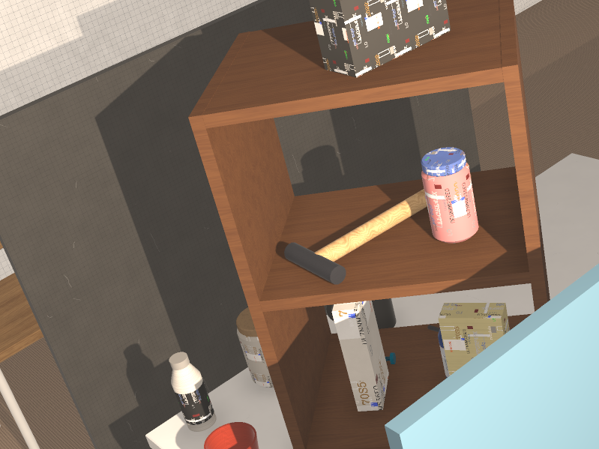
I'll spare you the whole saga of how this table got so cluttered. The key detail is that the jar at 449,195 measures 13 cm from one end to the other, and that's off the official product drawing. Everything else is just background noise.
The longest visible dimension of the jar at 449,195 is 13 cm.
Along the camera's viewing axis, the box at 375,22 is 117.5 cm out.
